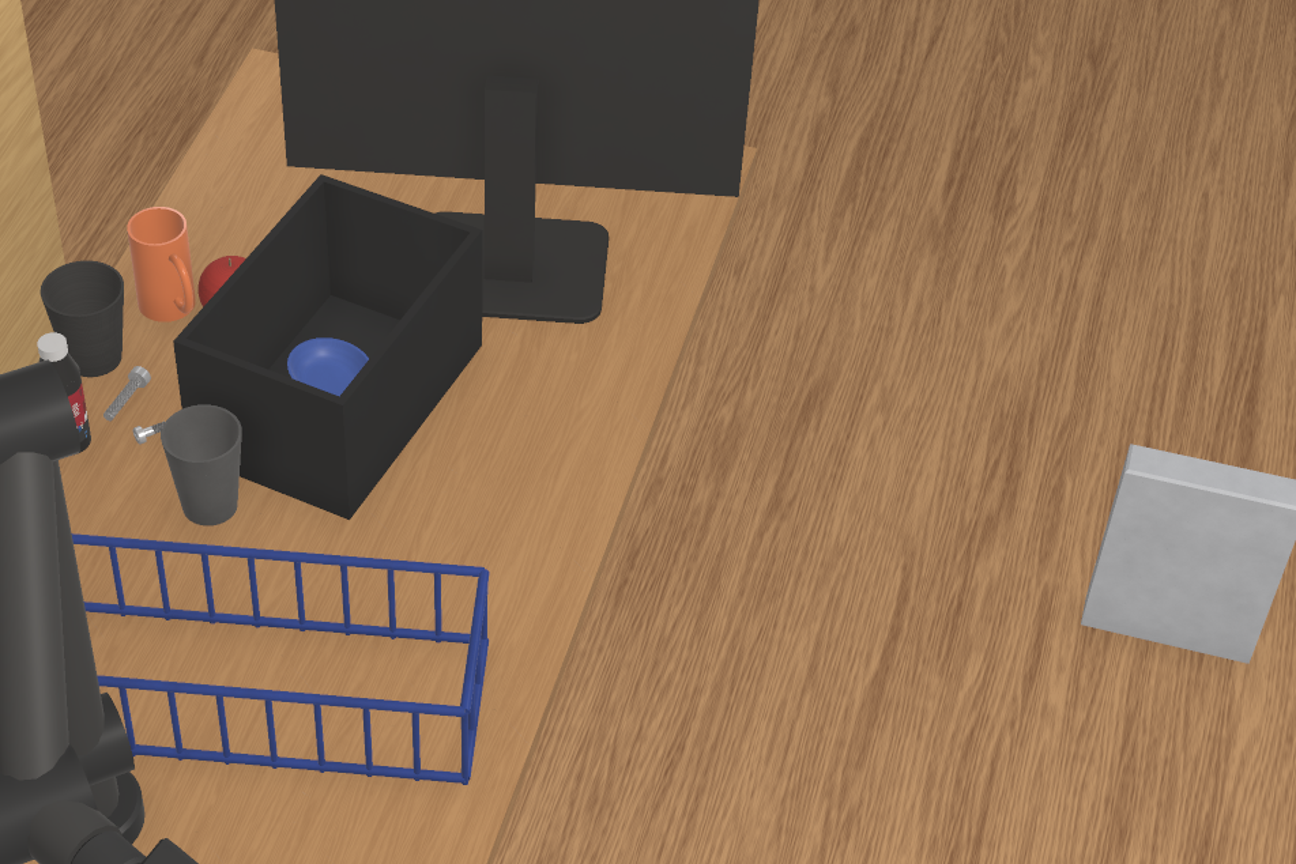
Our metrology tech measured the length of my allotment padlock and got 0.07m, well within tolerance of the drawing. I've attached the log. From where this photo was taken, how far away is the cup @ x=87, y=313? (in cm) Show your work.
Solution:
Actual size ~ 12.6 cm
Edges: (82, 261), (82, 376)
Size in the image = 376 - 261 = 115 px
Focal length ~ 2410 px
Distance from the camera = focal length * actual size / size in the image = 2410 * 12.6 / 115 = 264.1 cm
